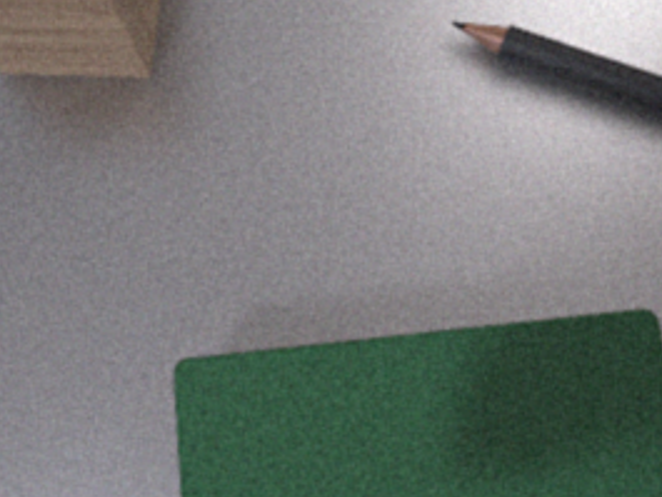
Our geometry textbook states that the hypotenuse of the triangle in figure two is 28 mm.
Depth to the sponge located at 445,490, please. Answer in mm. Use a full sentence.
Relative to the camera, the sponge located at 445,490 sits at a depth of 151 mm.
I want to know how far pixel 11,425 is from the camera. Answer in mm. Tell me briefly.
The depth at pixel 11,425 is 184 mm.
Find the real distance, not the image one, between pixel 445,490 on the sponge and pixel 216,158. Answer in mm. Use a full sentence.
A string stretched from pixel 445,490 on the sponge to pixel 216,158 would measure 101 mm.
